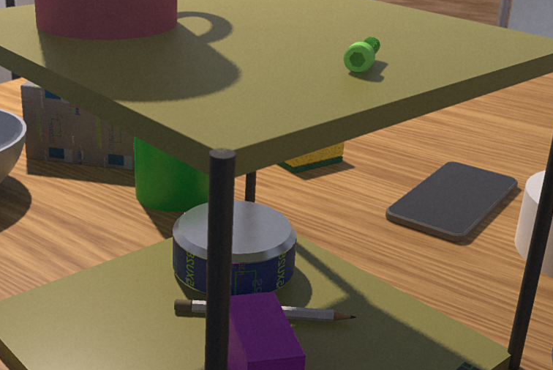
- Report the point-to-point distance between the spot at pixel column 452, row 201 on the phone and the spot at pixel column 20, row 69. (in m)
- 0.427 m.
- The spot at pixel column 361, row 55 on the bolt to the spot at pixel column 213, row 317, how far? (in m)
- 0.134 m.
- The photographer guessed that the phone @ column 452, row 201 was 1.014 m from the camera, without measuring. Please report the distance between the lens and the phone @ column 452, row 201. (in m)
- 0.663 m.
